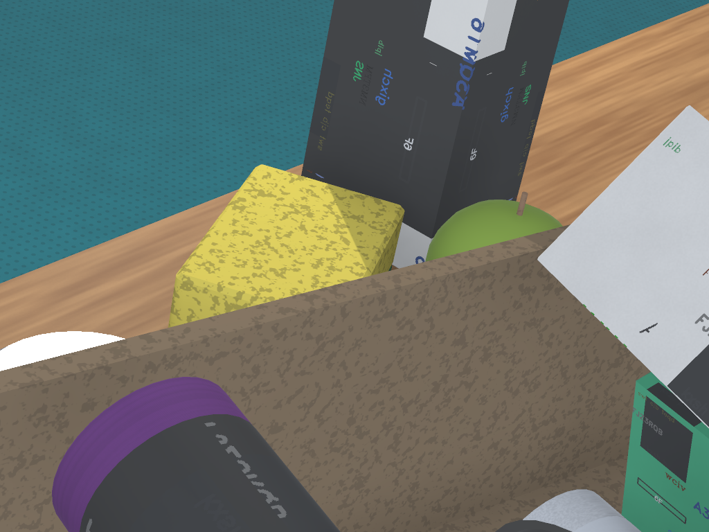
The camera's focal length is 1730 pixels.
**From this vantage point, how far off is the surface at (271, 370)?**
52.4 cm

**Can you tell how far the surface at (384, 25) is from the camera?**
74.5 cm

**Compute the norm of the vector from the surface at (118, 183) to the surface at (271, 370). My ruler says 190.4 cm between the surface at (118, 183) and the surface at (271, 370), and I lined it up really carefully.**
190.4 cm

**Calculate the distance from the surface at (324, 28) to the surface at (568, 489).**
236.4 cm

